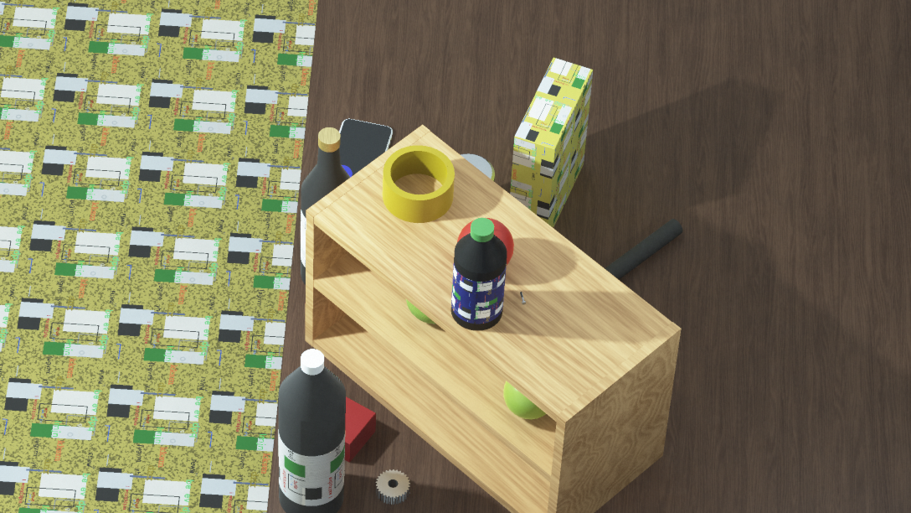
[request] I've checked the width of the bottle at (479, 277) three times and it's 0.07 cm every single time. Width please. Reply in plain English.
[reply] I think there's been a mix-up: it looks like 0.07 m, not 0.07 cm.
